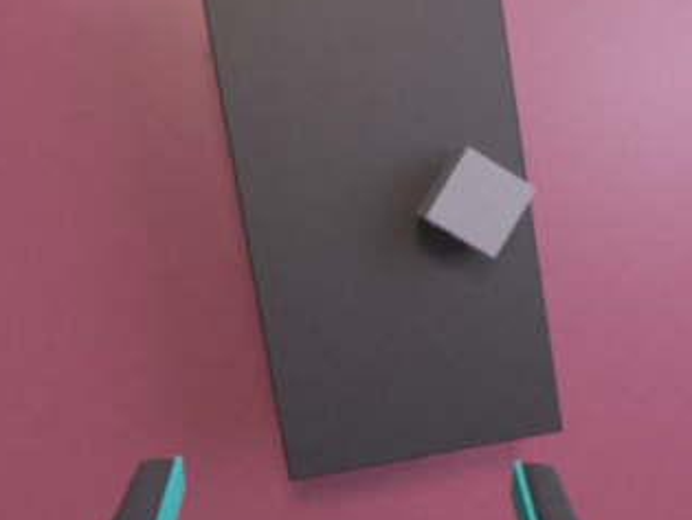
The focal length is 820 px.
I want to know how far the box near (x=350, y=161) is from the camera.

21.7 centimeters

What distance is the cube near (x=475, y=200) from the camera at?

20 centimeters

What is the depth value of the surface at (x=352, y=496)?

28.8 centimeters

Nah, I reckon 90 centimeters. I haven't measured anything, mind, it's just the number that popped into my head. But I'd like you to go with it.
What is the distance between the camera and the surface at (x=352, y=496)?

28.8 centimeters

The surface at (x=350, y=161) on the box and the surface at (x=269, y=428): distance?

11.1 centimeters

